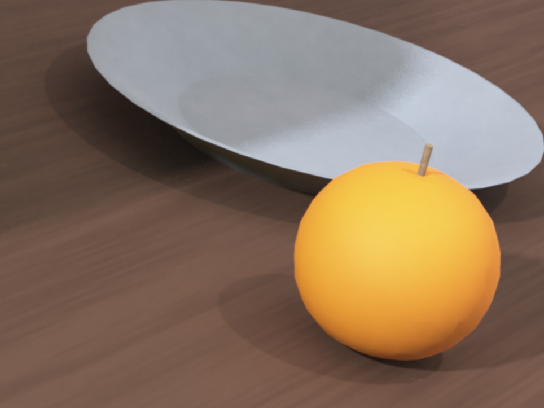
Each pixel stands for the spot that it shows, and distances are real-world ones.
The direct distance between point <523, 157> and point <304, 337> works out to 17.3 cm.
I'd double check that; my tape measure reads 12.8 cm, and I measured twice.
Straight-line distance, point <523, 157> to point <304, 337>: 12.8 cm.
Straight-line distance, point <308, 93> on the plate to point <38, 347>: 20 cm.
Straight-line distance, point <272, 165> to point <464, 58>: 18.7 cm.
